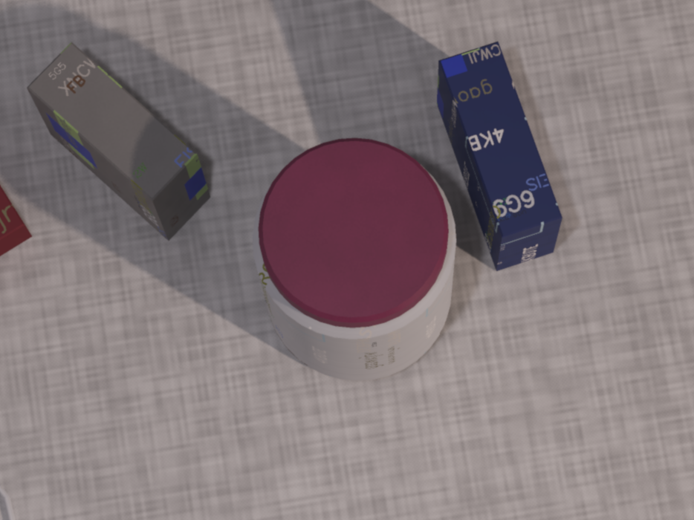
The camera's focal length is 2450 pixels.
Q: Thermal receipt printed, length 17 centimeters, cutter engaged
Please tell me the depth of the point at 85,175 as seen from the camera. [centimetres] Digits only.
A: 120
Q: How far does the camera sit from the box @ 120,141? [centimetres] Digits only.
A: 112
